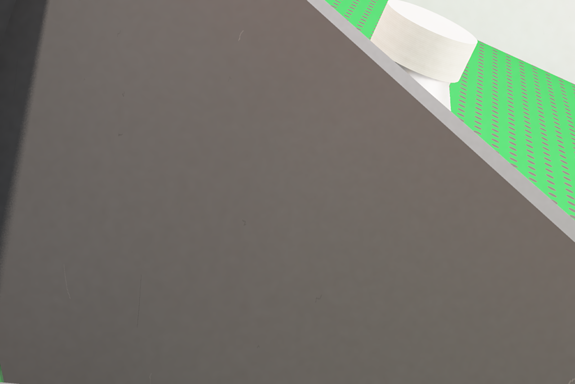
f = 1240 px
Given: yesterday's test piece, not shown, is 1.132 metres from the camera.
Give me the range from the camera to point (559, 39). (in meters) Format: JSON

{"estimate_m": 1.201}

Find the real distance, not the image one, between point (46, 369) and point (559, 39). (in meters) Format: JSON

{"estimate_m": 0.963}

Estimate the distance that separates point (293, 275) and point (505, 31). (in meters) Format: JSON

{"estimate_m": 1.016}

